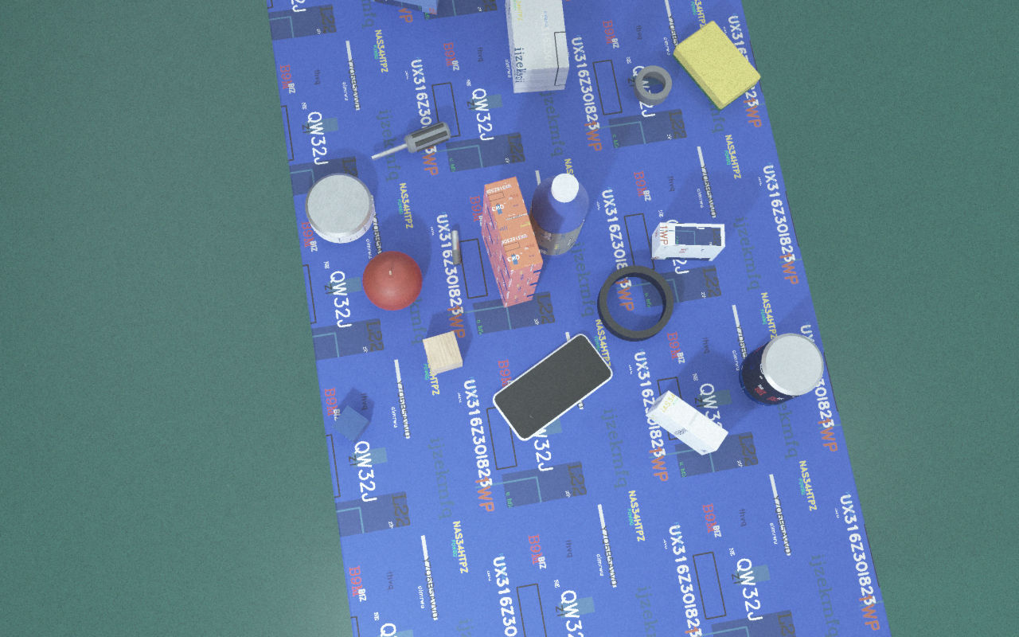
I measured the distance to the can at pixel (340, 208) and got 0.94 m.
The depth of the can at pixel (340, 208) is 0.94 m.
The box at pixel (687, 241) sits 0.92 m from the camera.
